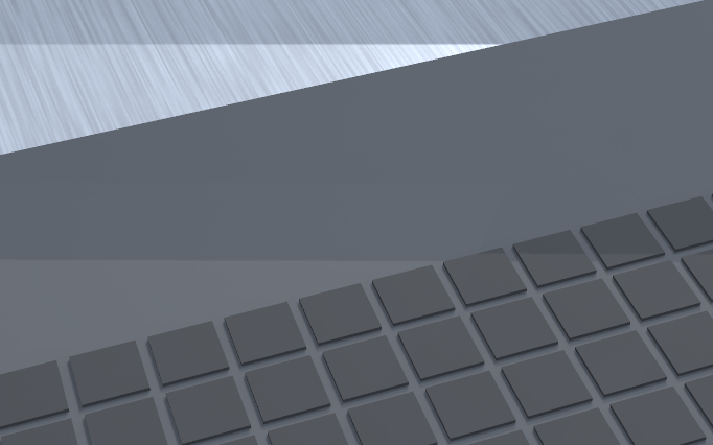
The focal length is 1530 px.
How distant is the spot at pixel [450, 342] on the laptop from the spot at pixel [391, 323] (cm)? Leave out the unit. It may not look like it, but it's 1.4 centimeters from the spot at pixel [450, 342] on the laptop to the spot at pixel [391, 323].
1.4

